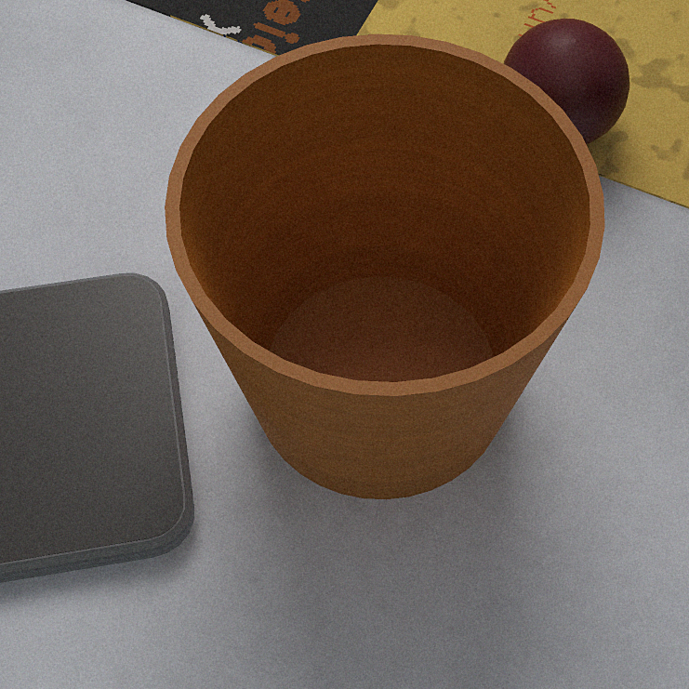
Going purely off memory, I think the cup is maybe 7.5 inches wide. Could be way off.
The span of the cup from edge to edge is 3.5 inches.
